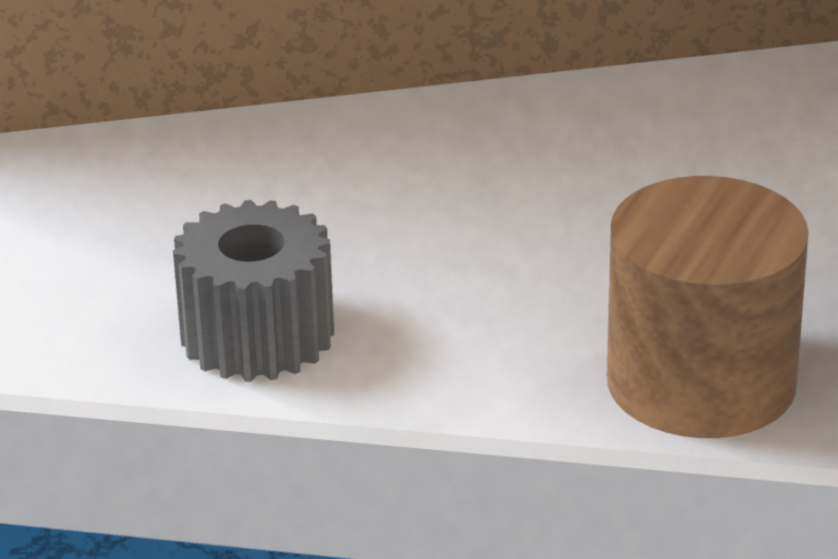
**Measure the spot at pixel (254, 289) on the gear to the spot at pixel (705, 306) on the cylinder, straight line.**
0.077 m.

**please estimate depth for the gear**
0.449 m.

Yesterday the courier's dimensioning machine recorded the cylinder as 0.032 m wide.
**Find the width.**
0.032 m.

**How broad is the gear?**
0.027 m.

